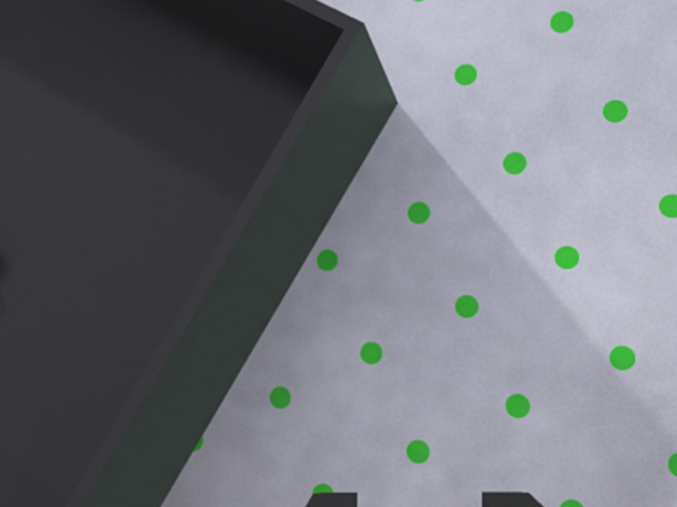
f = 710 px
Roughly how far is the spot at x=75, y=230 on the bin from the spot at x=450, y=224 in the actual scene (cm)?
13.4

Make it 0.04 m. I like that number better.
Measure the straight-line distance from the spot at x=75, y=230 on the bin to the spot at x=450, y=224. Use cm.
13.4

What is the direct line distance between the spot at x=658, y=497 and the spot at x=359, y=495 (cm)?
8.8

